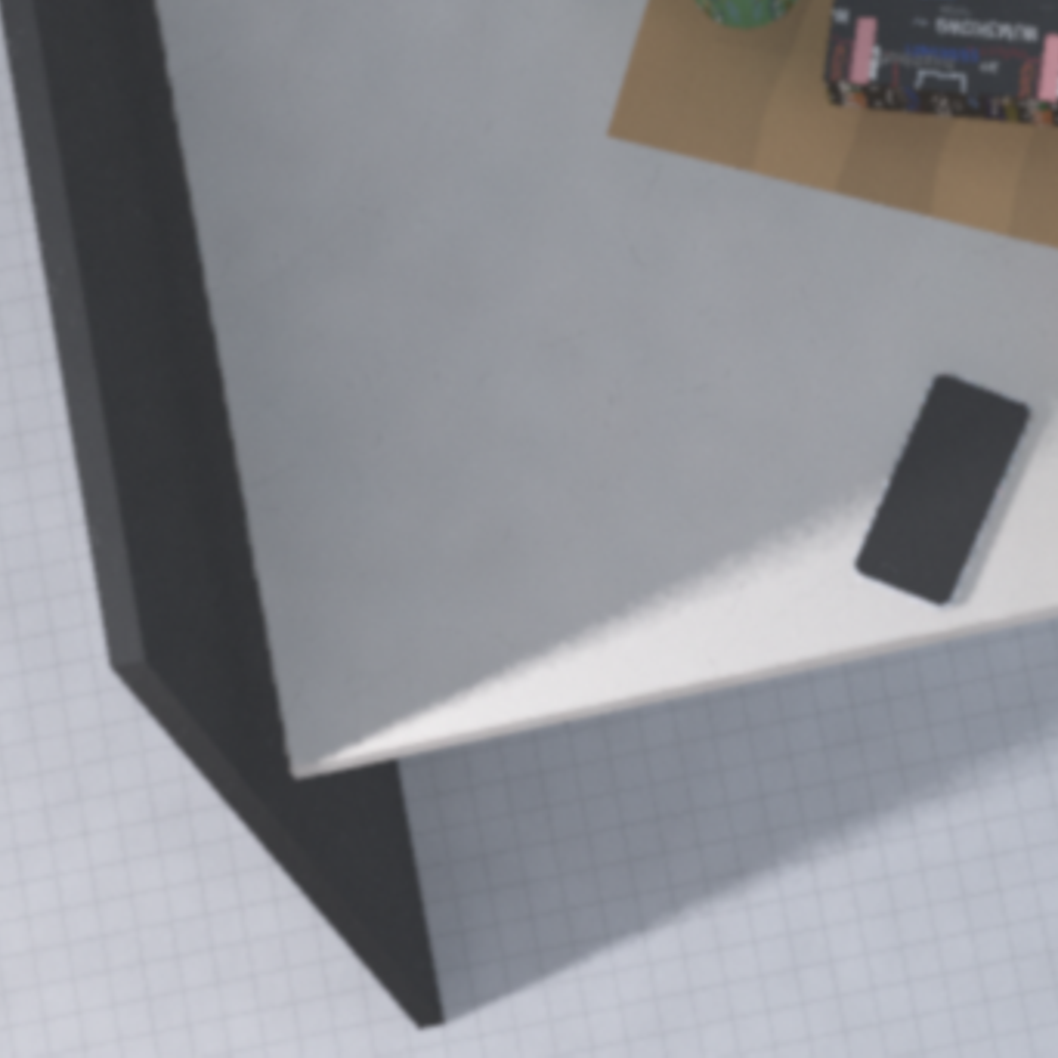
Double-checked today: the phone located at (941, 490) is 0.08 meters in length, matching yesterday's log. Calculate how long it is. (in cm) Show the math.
Physical span: about 8.0 cm (as stated)
Answer: 8.0 cm
